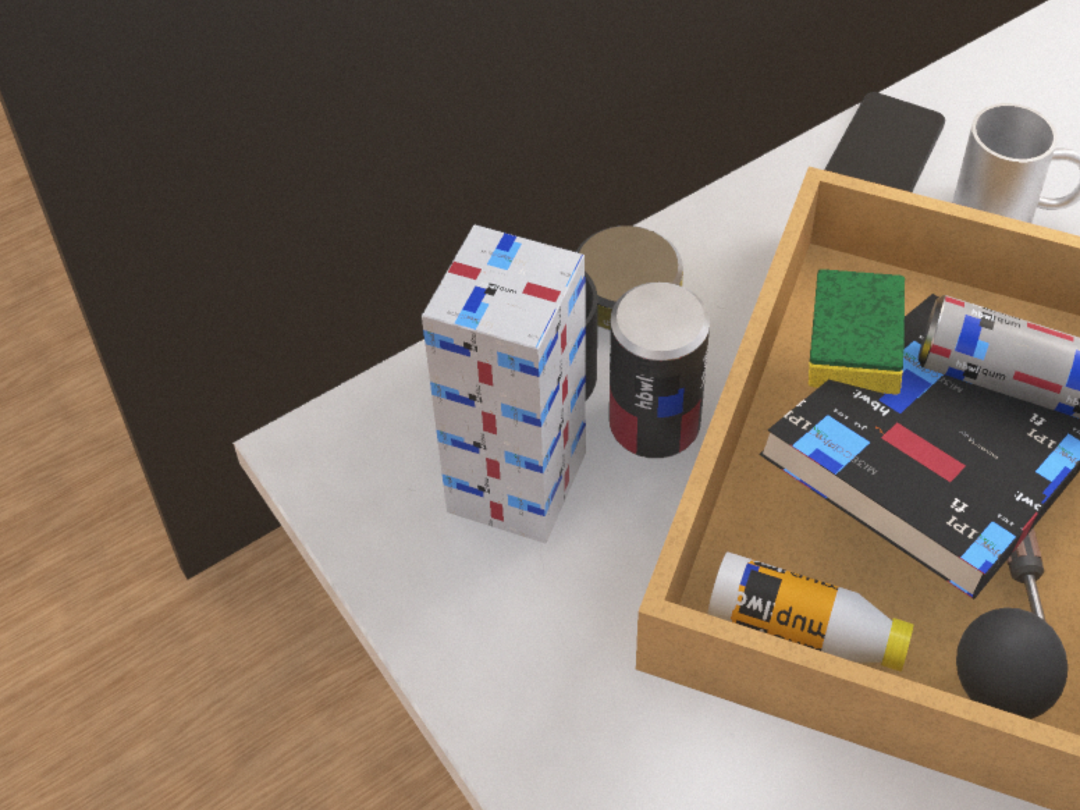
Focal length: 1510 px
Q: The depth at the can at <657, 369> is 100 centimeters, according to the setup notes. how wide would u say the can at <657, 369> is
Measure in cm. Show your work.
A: Depth = 100.0 cm (as stated)
Opposite edges: (610, 370), (704, 370)
Size in pixels = 704 − 610 = 94 px
Actual size = depth × size in pixels / focal length = 100.0 × 94 / 1510 = 6.2 cm
